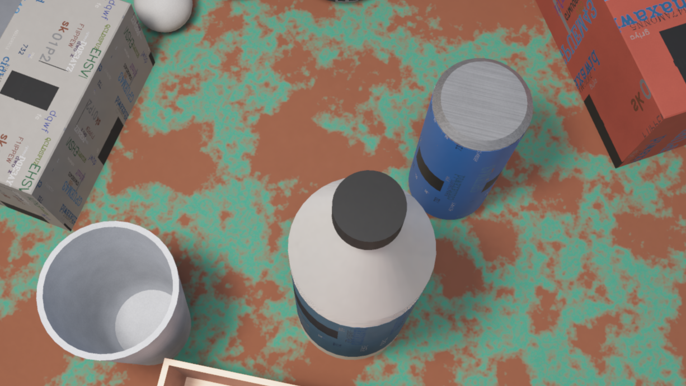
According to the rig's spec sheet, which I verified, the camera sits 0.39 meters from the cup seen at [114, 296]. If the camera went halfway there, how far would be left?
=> 0.195 meters.
